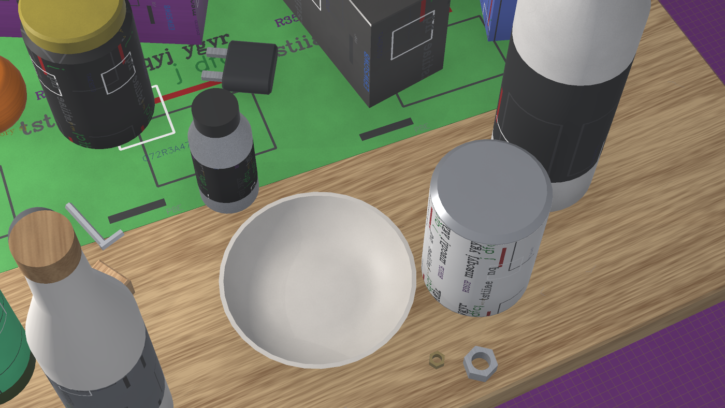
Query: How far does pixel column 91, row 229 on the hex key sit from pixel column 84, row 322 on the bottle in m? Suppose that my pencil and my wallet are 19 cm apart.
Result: 0.225
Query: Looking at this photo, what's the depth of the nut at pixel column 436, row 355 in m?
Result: 0.747
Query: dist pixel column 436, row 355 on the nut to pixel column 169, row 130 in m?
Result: 0.26
